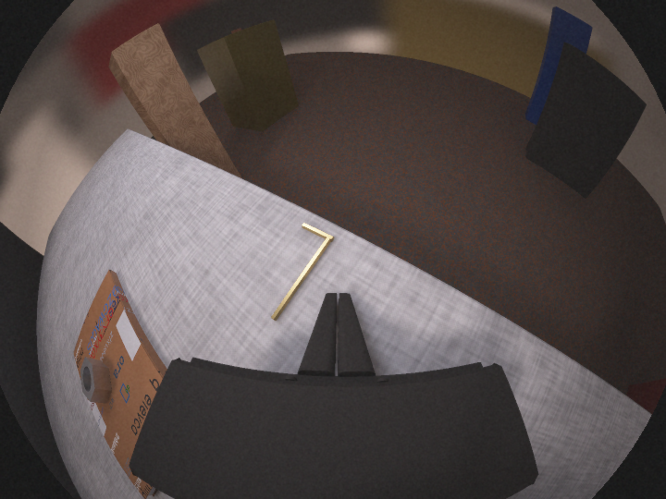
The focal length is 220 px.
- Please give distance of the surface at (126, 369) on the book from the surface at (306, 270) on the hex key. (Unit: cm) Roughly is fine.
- approx 18 cm
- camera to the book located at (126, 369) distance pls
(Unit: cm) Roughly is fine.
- Around 11 cm.
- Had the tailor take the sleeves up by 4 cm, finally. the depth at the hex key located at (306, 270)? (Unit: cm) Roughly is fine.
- It's roughly 14 cm from the lens.
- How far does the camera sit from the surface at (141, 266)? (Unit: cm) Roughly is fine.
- Close to 17 cm.
